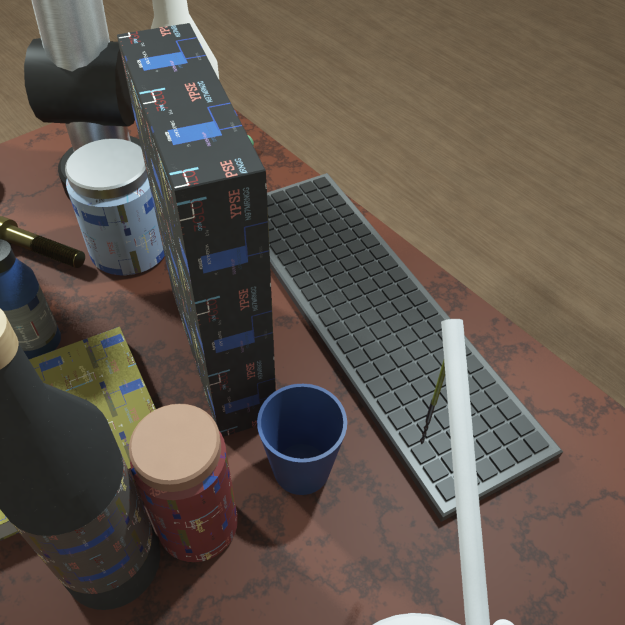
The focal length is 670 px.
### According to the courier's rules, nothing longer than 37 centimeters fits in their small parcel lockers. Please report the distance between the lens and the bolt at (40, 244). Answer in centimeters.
Approx. 73.1 centimeters.

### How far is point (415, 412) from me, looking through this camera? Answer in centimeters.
Approx. 61 centimeters.

